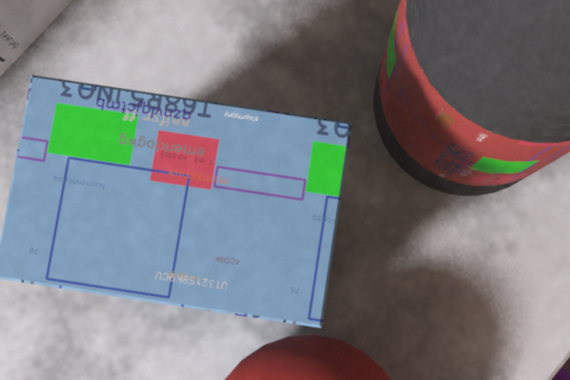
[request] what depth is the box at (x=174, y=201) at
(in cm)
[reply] It's about 31.1 centimeters away.
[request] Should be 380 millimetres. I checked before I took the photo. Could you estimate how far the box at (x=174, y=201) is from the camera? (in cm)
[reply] Depth: 38 centimeters.
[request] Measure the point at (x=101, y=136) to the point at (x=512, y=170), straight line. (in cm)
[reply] It comes to 19.5 centimeters.
